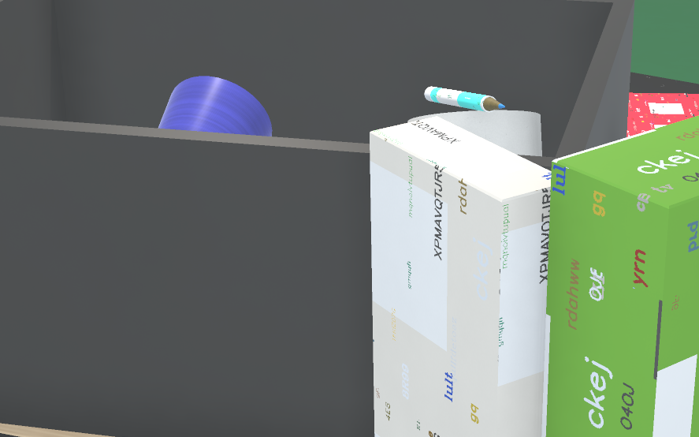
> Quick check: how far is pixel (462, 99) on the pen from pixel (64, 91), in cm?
30.9 centimeters.
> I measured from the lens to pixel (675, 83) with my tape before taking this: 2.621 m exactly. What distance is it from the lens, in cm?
262.1 centimeters.
